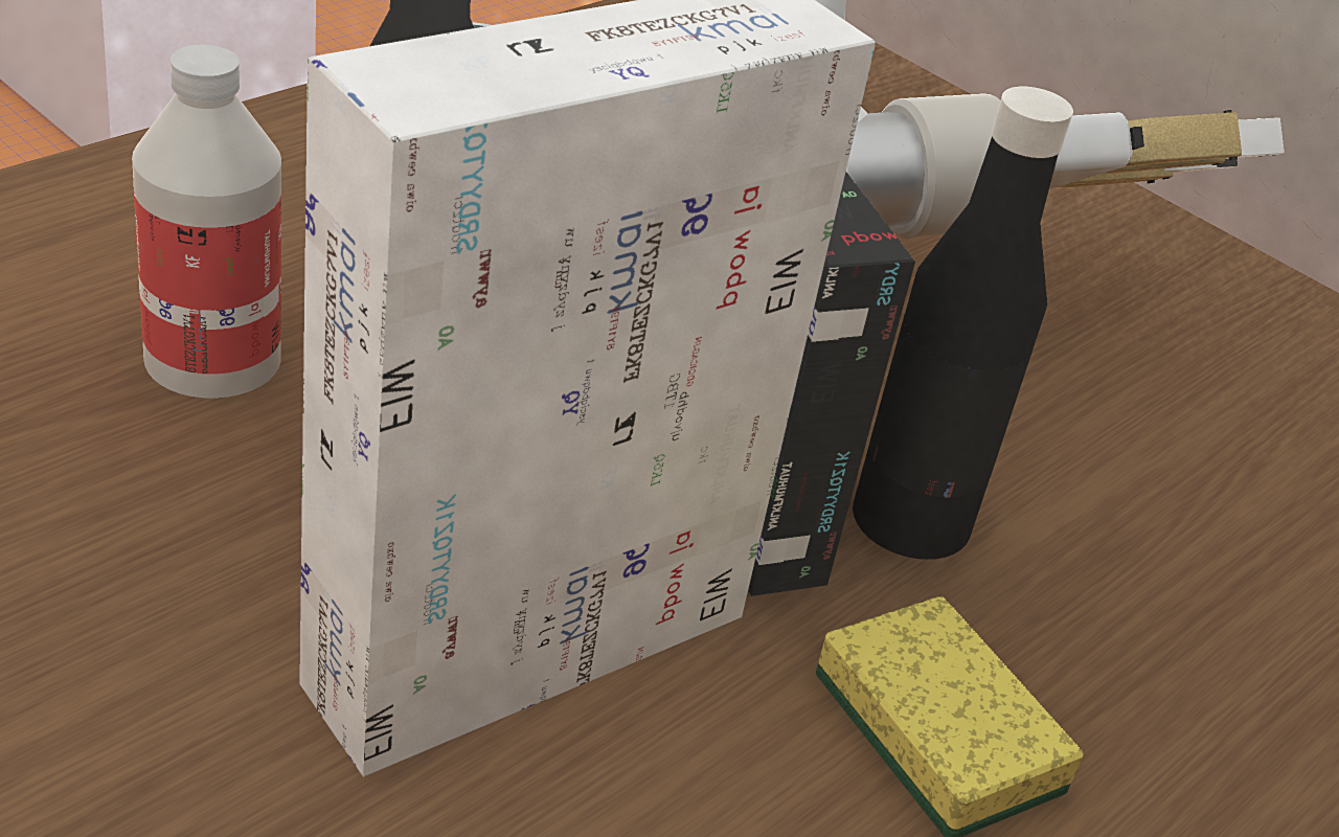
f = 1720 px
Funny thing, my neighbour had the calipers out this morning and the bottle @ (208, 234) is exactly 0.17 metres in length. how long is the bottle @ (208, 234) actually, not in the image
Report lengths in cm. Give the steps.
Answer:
Real size ≈ 17.0 cm (your figure)
So the length is 17.0 cm.
